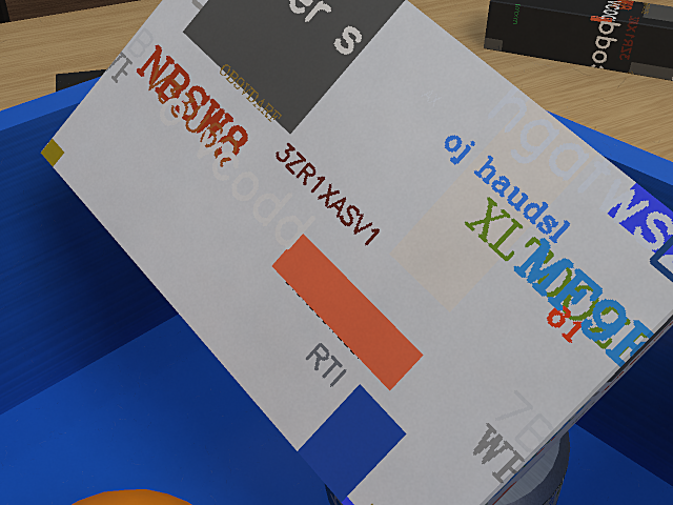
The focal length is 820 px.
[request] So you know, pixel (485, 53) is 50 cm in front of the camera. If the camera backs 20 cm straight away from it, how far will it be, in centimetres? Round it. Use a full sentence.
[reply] That comes to 70 cm.
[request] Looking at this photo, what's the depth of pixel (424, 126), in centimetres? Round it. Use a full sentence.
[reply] The depth at pixel (424, 126) is 17 cm.
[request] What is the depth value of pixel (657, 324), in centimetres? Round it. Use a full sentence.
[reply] In camera coordinates, pixel (657, 324) has a depth of 15 cm.
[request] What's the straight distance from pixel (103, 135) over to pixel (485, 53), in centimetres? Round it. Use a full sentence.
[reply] As the crow flies, pixel (103, 135) to pixel (485, 53) is 35 cm.
